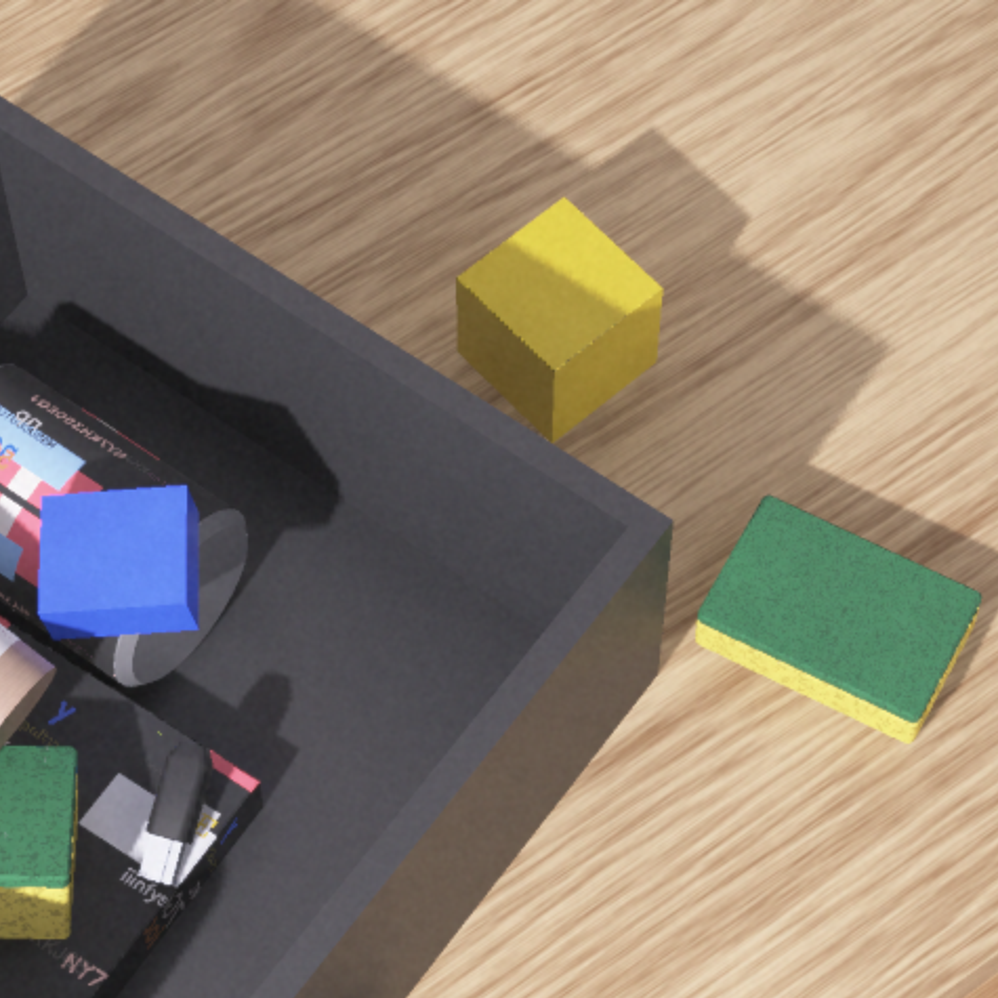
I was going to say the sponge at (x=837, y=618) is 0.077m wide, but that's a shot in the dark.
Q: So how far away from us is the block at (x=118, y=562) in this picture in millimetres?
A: 1166 mm
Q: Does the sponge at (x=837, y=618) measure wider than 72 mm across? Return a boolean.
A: false
